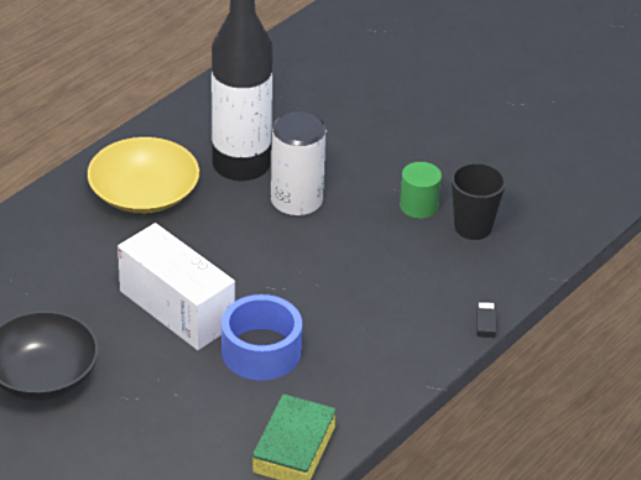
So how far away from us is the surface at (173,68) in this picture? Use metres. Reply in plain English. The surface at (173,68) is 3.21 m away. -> It's 3.21 m away.
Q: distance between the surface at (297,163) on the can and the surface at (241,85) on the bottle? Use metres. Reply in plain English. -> Straight line: 0.09 m.
